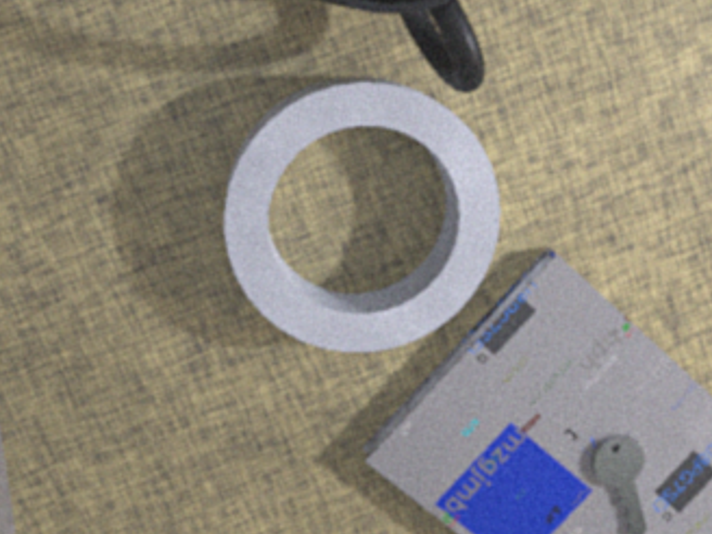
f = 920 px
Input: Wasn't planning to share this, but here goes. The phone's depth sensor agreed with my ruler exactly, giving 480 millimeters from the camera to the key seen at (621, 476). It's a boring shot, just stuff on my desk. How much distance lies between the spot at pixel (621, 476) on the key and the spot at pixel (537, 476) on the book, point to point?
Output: 43 millimeters
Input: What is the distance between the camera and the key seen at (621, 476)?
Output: 480 millimeters
